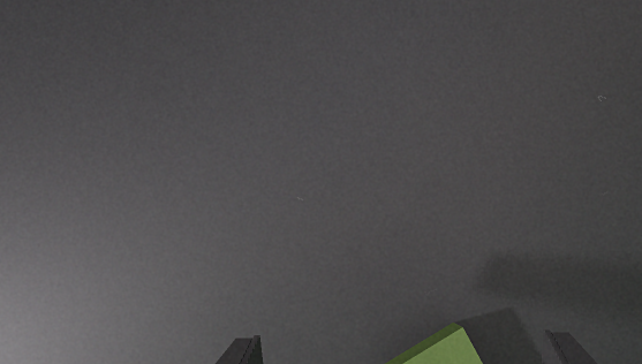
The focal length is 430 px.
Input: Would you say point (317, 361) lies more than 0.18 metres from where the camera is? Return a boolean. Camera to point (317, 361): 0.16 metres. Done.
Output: False
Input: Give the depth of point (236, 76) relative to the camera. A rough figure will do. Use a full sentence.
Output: Point (236, 76) has a depth from the camera of 0.18 metres.
